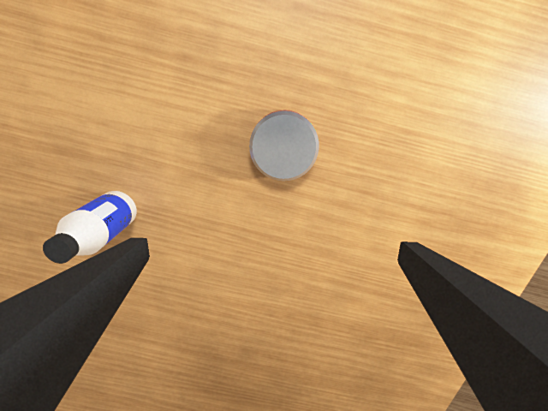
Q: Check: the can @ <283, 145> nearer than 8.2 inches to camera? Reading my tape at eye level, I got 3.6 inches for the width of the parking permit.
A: No.
